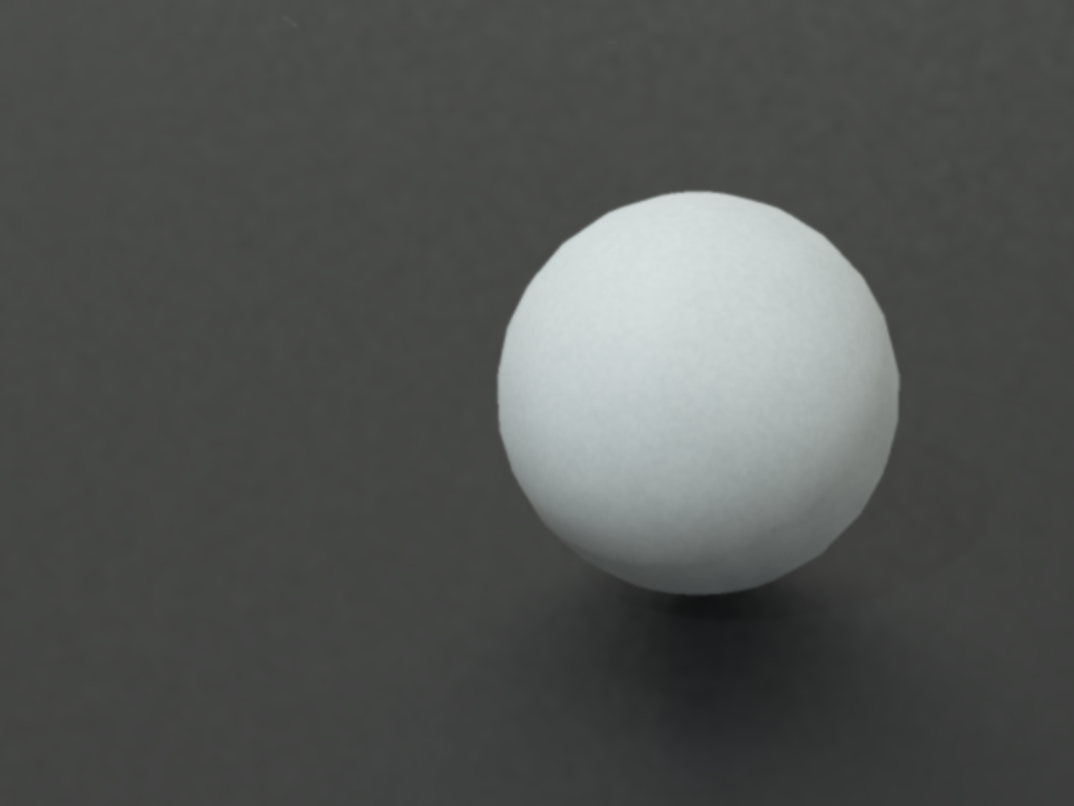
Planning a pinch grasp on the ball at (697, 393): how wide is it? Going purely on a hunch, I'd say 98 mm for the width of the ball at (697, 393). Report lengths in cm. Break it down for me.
Depth ≈ 34.5 cm
Opposite edges: (552, 255), (841, 531)
Apparent size = √((841 - 552)² + (531 - 255)²) = 400 px
Focal length ≈ 3310 px
Physical size = depth × apparent size / focal length = 34.5 × 400 / 3310 = 4.2 cm
